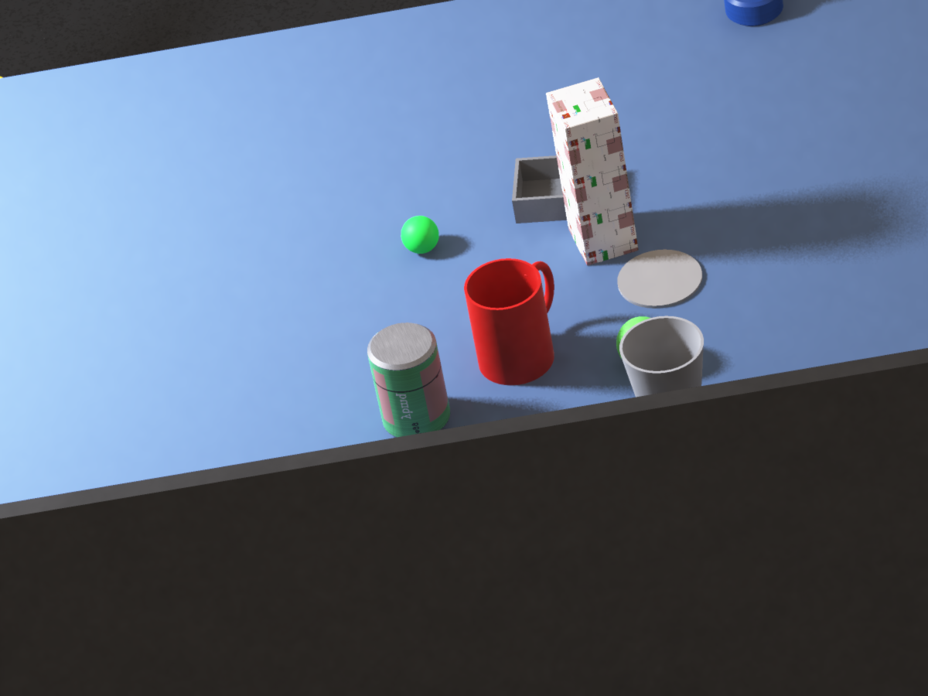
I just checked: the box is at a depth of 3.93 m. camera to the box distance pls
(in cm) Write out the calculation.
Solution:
Depth ≈ 393.0 cm, as given
There's nothing to calculate: the depth is 393.0 cm.
